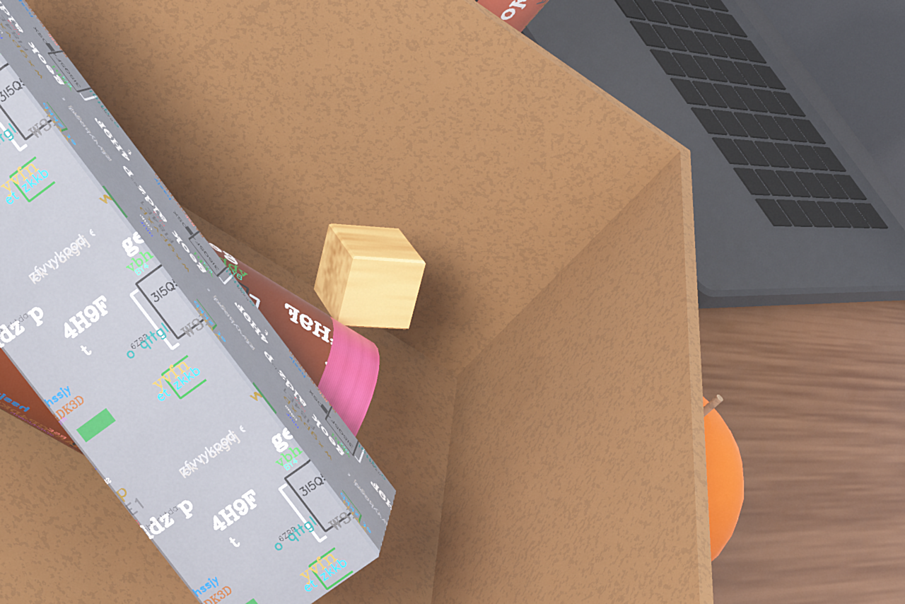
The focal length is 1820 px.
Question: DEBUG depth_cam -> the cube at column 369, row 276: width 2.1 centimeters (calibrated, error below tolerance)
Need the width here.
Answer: 2.1 centimeters.

